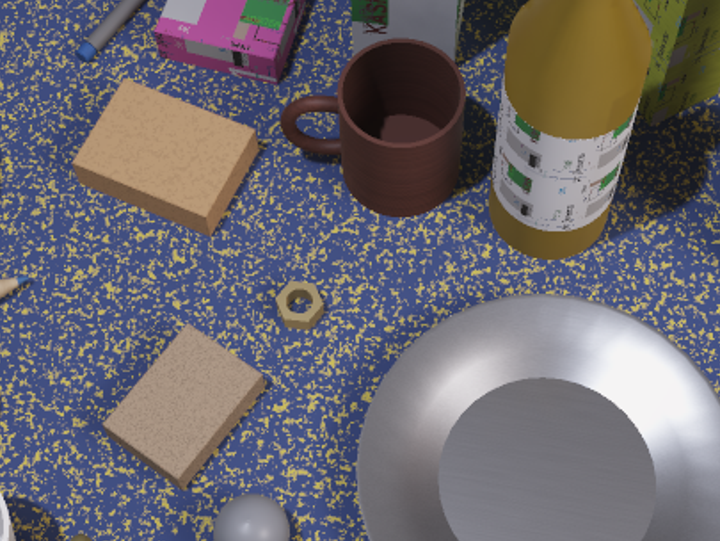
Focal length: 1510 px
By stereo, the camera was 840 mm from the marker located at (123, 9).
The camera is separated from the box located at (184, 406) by 730 mm.
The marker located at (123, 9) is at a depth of 840 mm.
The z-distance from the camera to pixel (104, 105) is 824 mm.
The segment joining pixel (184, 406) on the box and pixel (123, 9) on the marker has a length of 242 mm.
